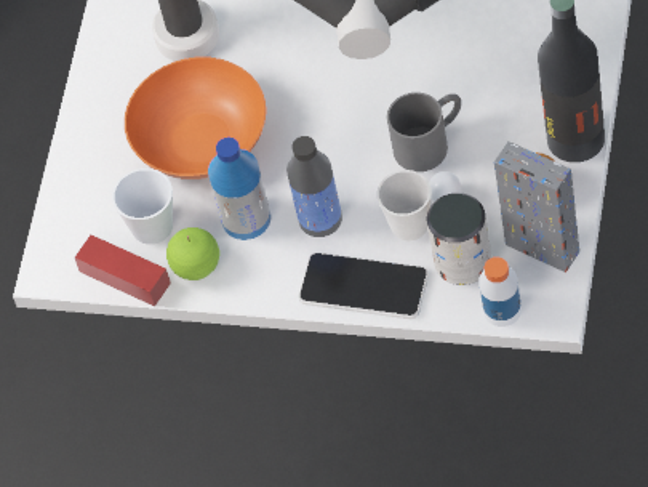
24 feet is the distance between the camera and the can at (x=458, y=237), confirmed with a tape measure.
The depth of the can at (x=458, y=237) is 24 feet.
